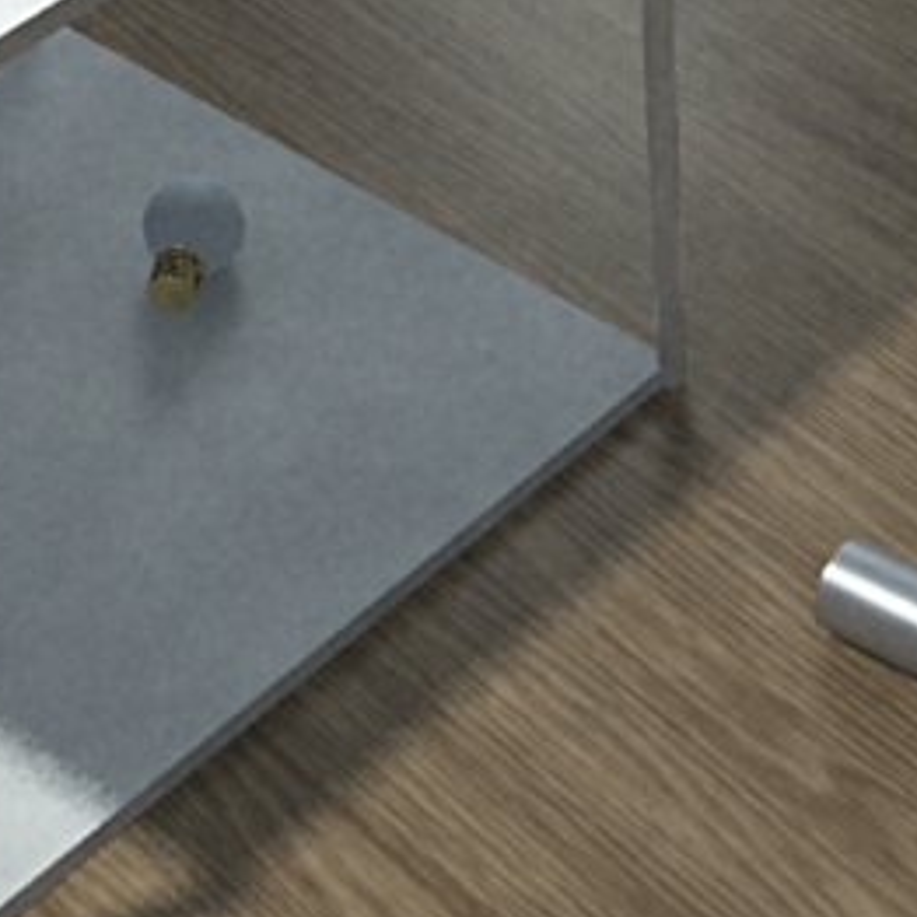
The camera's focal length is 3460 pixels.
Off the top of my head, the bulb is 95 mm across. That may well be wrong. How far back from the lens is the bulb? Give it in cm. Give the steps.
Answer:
Actual size: about 2.6 cm
Endpoints: (148, 243), (239, 243)
Size in pixels = 239 - 148 = 91 px
Depth = focal length * actual size / size in pixels = 3460 * 2.6 / 91 = 98.9 cm
